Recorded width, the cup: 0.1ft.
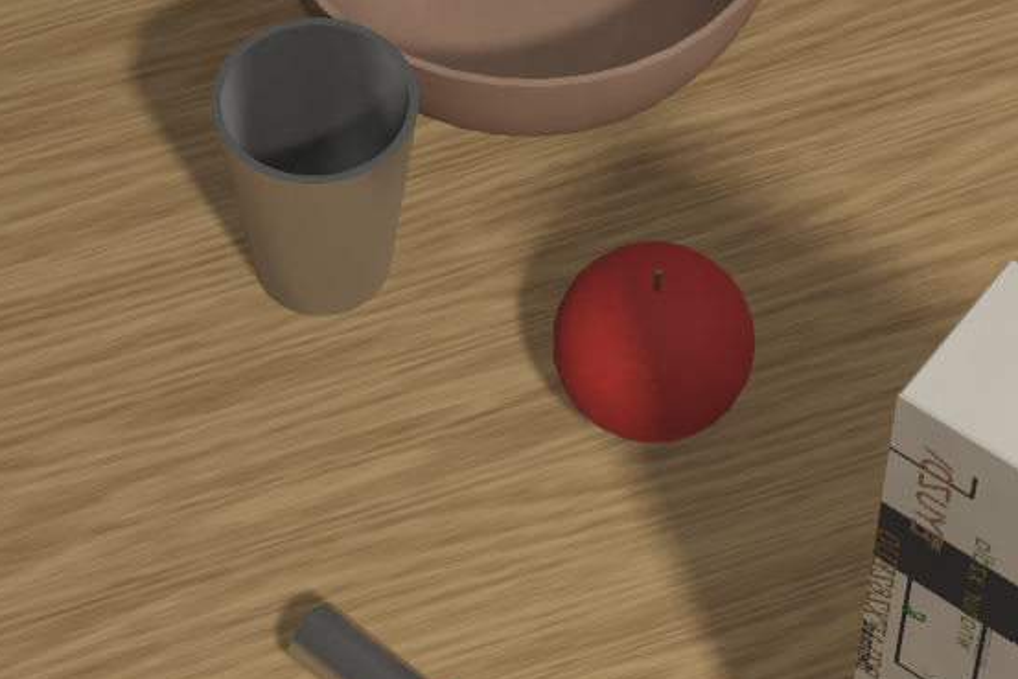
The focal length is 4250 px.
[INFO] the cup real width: 0.1ft
